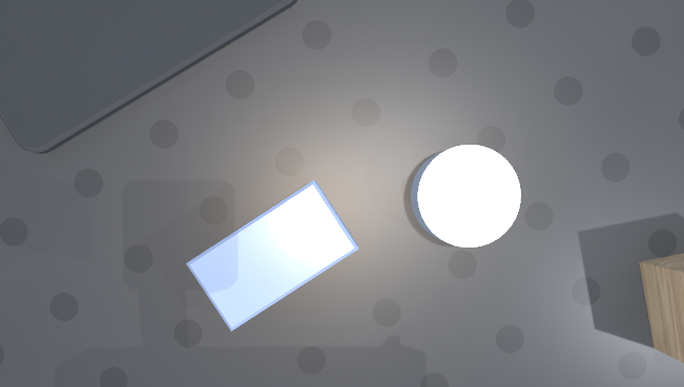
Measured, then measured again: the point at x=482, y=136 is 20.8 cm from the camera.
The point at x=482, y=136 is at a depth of 20.8 cm.
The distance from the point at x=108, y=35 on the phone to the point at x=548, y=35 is 17.1 cm.
